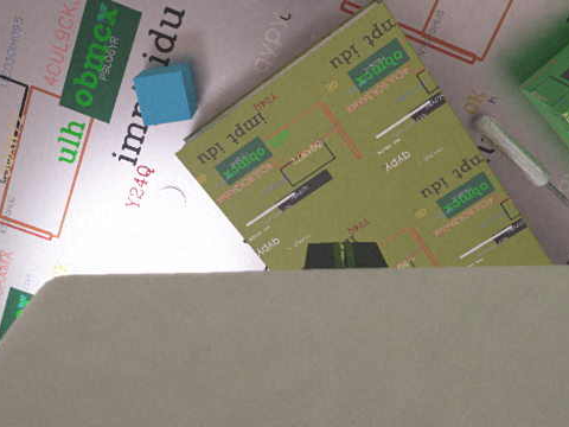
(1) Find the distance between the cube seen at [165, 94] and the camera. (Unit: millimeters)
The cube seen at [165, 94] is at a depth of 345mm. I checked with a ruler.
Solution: 345mm
